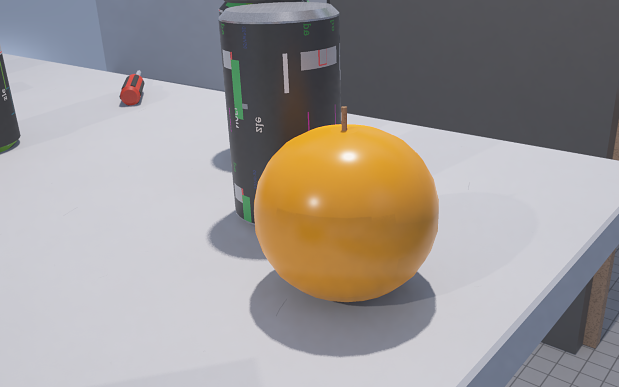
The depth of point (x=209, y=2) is 4.501 metres.
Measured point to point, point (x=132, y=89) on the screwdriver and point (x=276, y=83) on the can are 0.374 metres apart.
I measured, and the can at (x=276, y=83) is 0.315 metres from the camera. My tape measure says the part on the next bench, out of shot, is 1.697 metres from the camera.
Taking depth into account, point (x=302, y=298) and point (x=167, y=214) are 0.134 metres apart.
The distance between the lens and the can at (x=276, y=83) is 0.315 metres.
